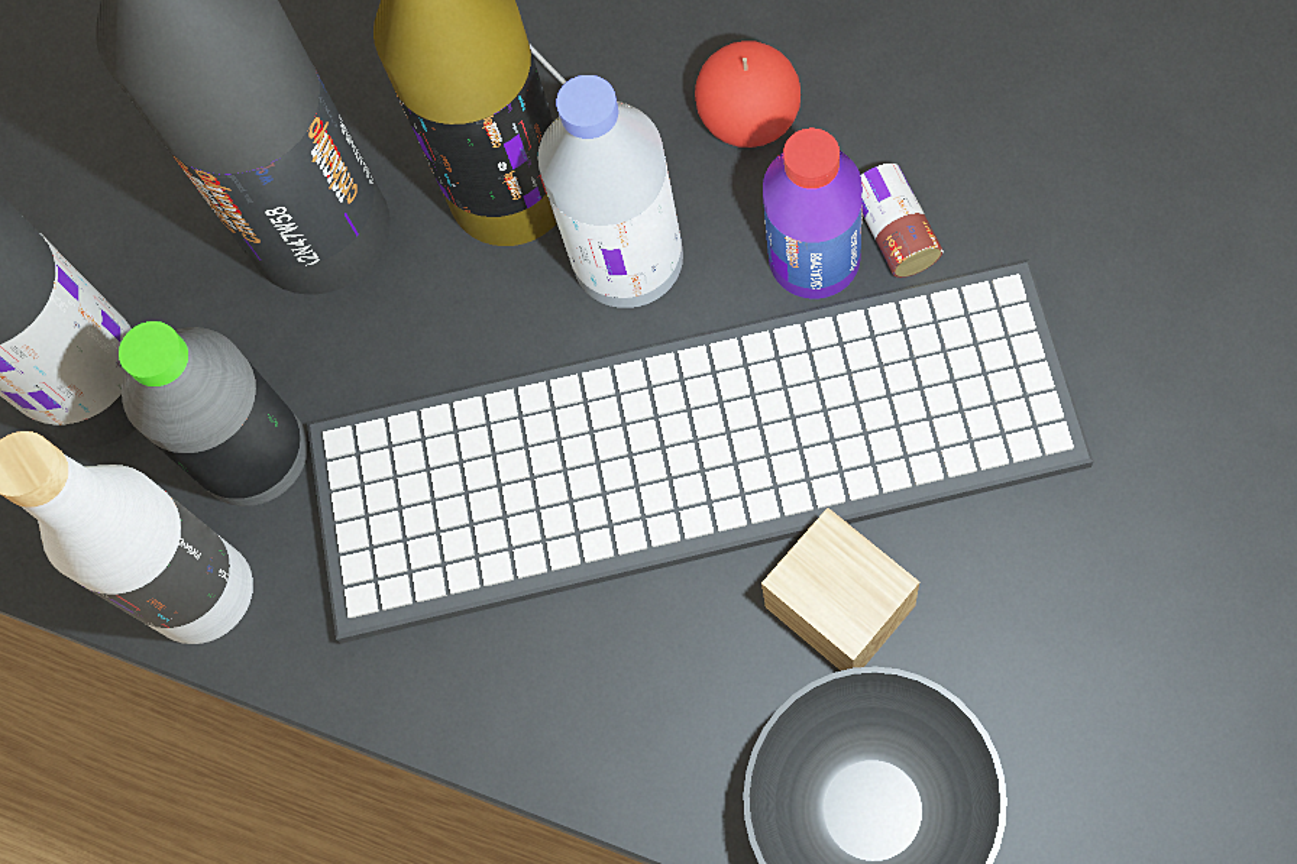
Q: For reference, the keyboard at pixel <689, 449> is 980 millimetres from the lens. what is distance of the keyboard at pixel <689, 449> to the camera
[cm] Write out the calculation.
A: Distance ≈ 98.0 cm (given)
Answer: 98.0 cm
